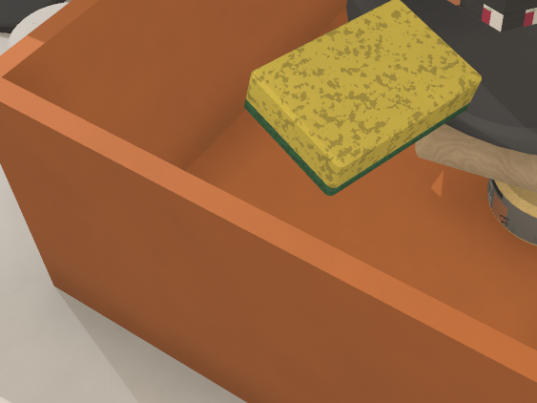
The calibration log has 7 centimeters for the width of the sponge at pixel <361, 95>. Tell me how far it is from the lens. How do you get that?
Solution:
Real size ≈ 7.0 cm, as given
Opposite edges: (325, 33), (401, 151)
Apparent size = √((401 - 325)² + (151 - 33)²) = 140 px
Focal length ≈ 940 px
Depth = focal length × real size / apparent size = 940 × 7.0 / 140 = 47.0 cm
